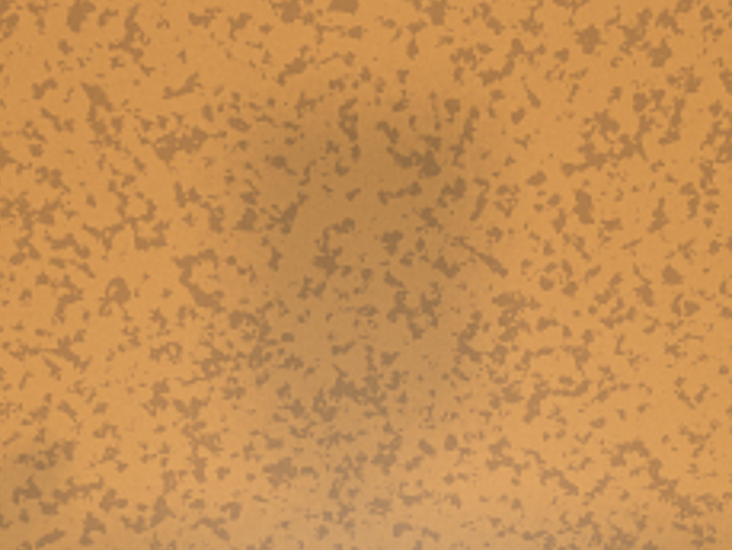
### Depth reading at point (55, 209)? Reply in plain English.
188 millimetres from the camera.

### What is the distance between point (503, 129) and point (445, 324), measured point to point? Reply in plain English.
Around 35 millimetres.

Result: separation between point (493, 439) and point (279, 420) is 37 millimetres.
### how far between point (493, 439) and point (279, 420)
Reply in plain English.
The stated value is 37 millimetres.

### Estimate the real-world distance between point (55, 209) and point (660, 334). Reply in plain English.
Straight line: 101 millimetres.

